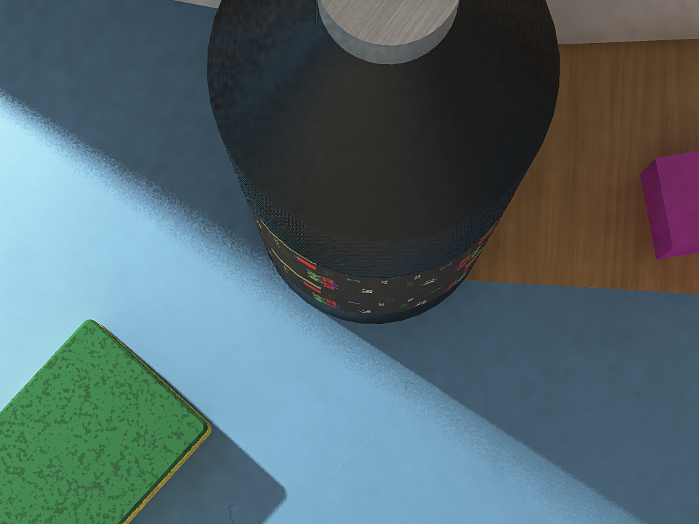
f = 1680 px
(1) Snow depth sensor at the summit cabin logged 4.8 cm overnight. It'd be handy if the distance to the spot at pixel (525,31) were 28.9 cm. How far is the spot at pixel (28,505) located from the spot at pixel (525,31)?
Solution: 30 cm
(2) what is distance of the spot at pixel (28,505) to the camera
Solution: 61 cm
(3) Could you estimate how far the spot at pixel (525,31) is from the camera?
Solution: 40 cm
